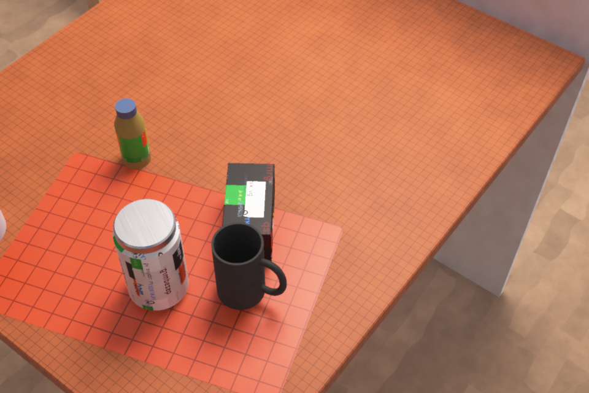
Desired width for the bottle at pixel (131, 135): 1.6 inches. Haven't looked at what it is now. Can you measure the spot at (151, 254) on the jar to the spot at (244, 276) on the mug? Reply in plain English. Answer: ~4.9 inches
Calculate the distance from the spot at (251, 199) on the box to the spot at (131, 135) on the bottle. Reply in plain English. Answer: Close to 8.5 inches.
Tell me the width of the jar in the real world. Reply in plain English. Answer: I'd say 3.2 inches.
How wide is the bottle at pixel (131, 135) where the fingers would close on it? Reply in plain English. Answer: 1.7 inches, roughly.
